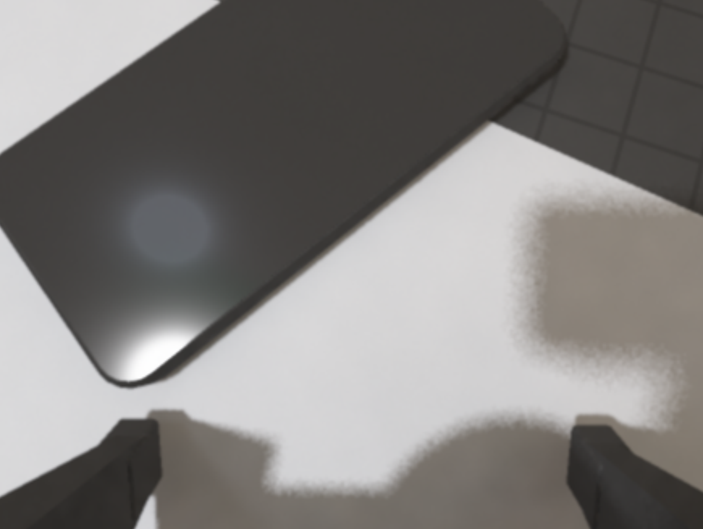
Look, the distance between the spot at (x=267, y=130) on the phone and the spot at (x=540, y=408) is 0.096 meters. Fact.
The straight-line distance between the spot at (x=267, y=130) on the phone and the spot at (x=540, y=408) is 0.096 meters.
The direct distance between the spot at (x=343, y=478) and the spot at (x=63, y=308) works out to 0.077 meters.
